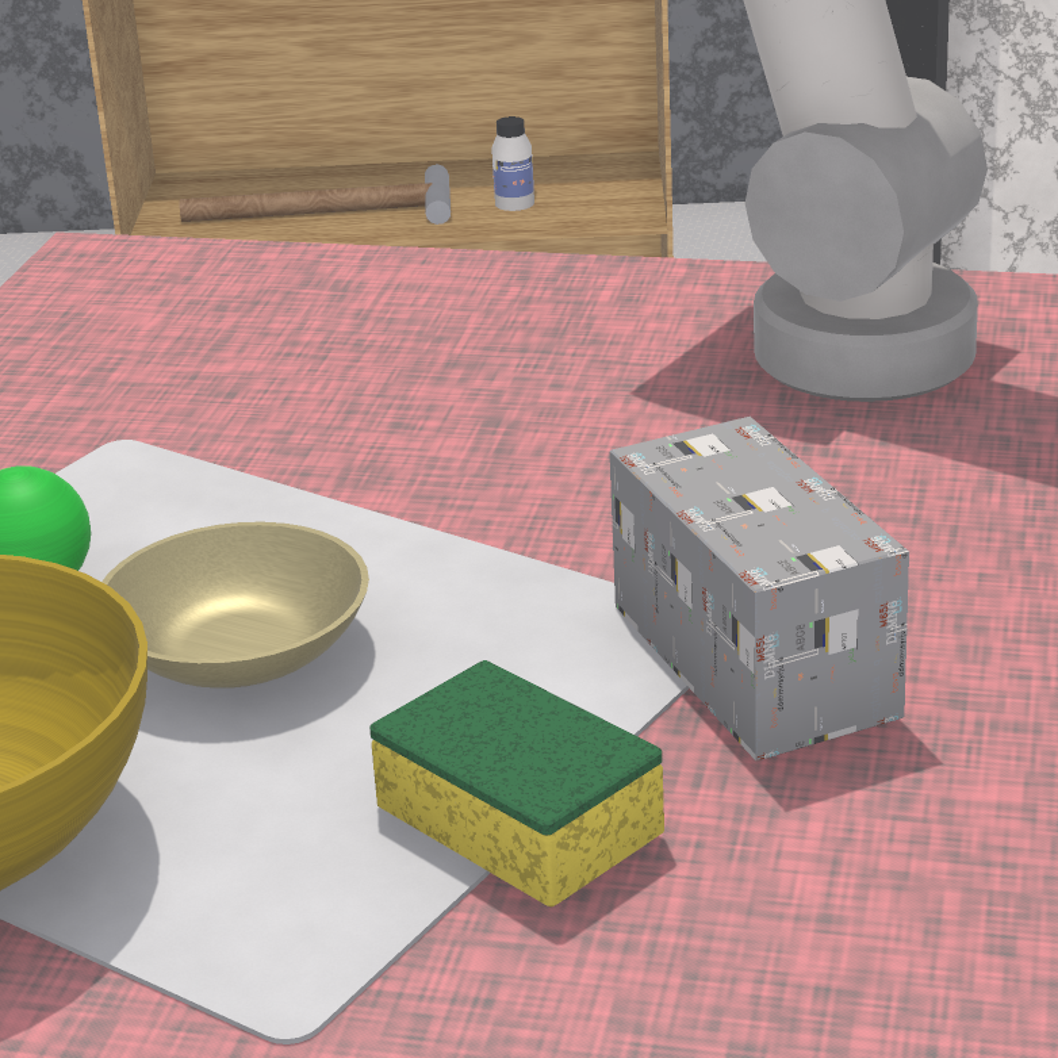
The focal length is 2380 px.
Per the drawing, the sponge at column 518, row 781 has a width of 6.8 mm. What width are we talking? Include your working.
6.8 mm can't be right, so I'll go by the picture.
Depth ≈ 84.5 cm
Edge pixels: (473, 860), (558, 697)
Apparent span = sqrt((558 - 473)^2 + (860 - 697)^2) = 184 px
Real span = depth * apparent span / focal length = 84.5 * 184 / 2380 = 6.5 cm
